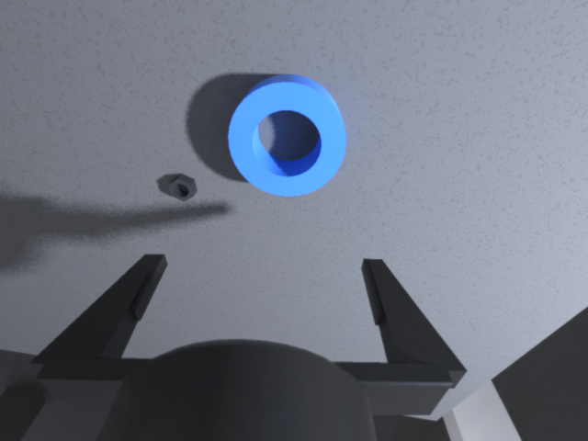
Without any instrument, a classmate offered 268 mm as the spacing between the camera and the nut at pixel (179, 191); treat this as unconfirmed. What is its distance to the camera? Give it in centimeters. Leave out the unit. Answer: 17.3
